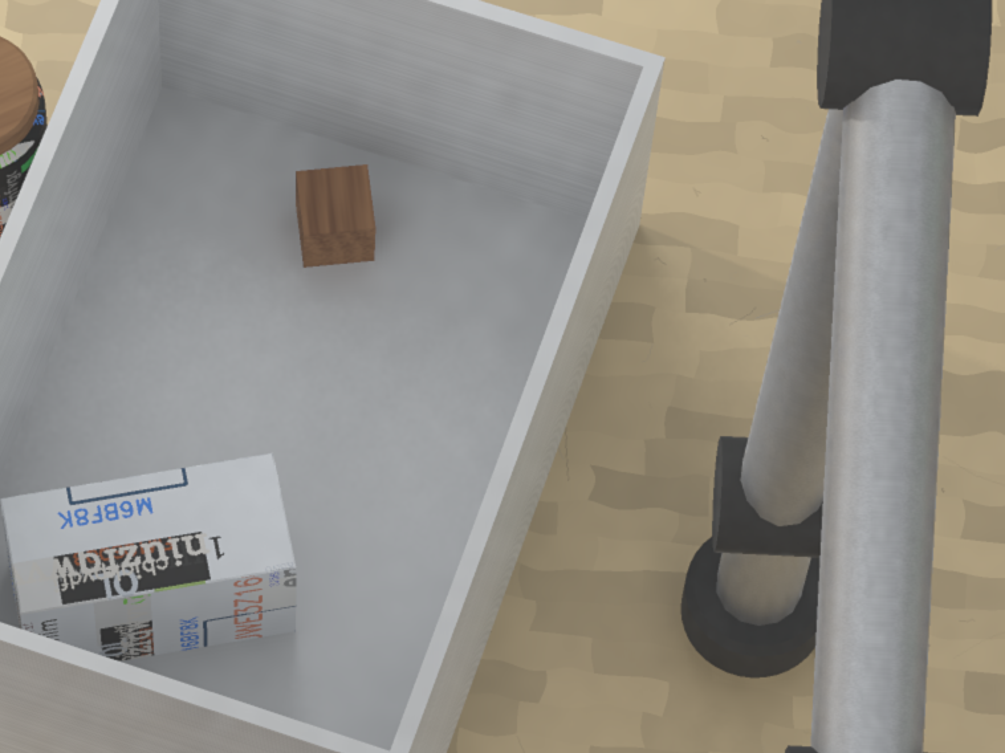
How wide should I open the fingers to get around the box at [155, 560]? The box at [155, 560] has a width of 0.13 meters.
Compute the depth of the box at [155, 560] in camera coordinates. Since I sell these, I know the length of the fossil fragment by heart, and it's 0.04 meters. Relative to the camera, the box at [155, 560] sits at a depth of 2.23 meters.
